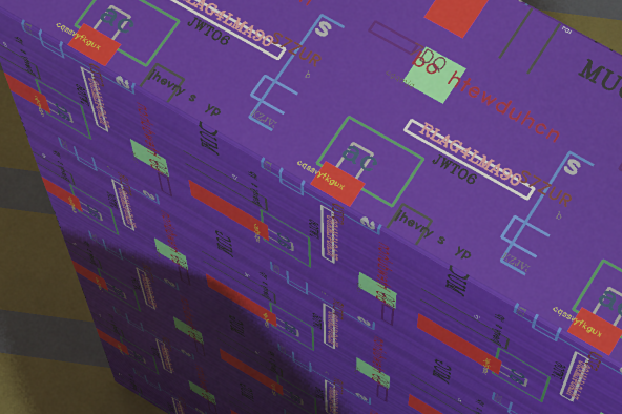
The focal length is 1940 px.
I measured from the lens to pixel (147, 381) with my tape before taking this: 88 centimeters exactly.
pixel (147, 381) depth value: 88 centimeters.
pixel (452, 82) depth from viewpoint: 55.9 centimeters.
